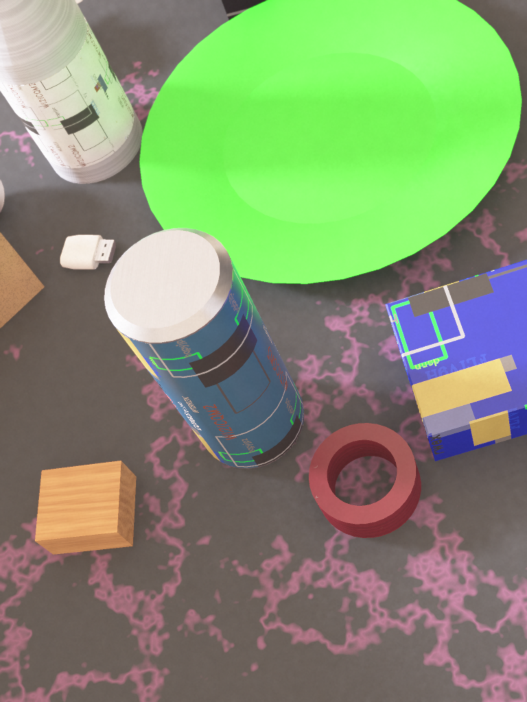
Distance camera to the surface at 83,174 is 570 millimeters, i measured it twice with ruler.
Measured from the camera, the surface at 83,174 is 570 millimeters away.
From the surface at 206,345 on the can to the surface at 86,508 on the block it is 124 millimeters.
